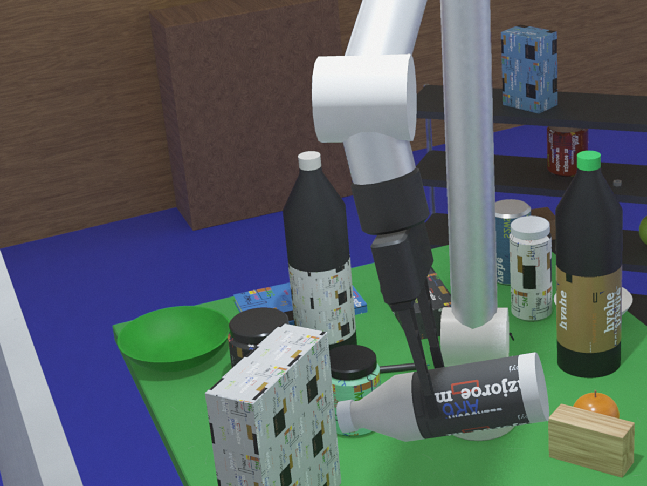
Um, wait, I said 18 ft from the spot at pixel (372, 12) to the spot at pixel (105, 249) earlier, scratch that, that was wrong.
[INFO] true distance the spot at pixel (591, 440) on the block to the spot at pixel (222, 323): 2 ft
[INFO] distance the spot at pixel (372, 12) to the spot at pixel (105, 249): 11 ft
